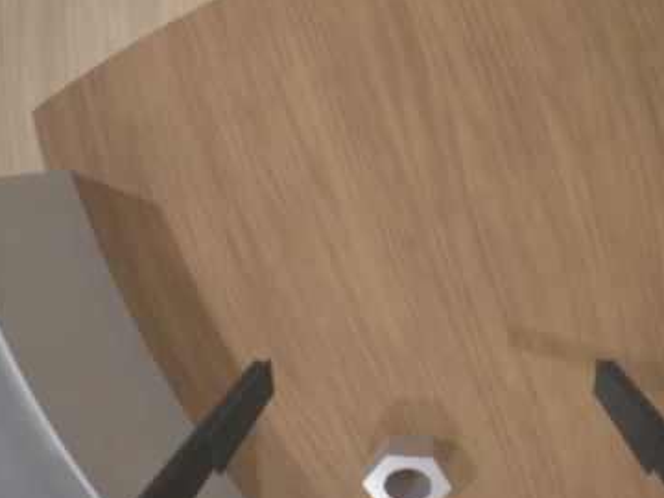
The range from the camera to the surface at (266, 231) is 22.4 cm.
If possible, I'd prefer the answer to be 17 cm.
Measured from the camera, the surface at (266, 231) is 22.4 cm away.
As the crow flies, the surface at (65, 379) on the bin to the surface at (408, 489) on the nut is 17.9 cm.
